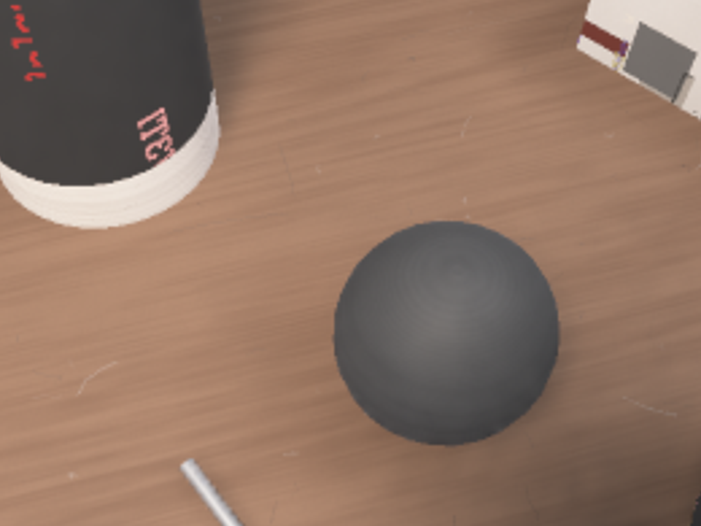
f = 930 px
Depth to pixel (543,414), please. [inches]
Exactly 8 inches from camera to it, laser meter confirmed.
8
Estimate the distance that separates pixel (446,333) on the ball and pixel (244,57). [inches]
5
